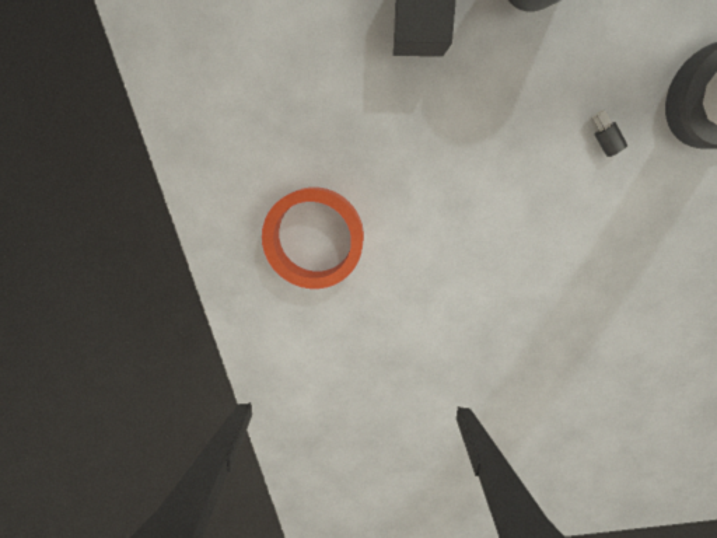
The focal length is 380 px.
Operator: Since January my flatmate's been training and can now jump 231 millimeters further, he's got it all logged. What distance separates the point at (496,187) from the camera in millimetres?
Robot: 372 millimeters
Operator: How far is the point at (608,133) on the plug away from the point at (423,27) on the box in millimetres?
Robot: 190 millimeters
